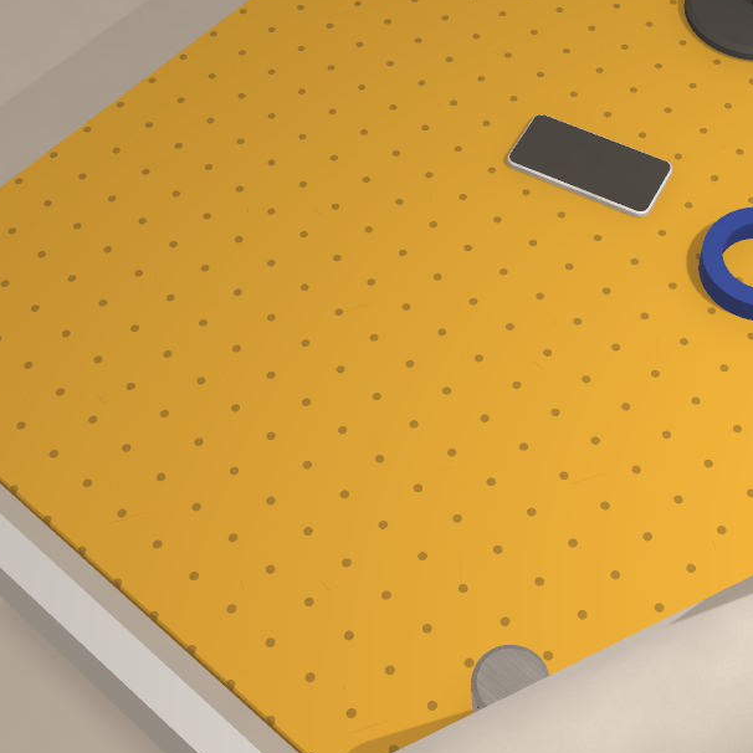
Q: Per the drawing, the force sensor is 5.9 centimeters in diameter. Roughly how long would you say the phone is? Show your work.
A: Depth ≈ 118.3 cm
Opposite edges: (519, 136), (660, 192)
Apparent size = √((660 - 519)² + (192 - 136)²) = 152 px
Focal length ≈ 1210 px
Actual size = depth · apparent size / focal length = 118.3 · 152 / 1210 = 14.9 cm
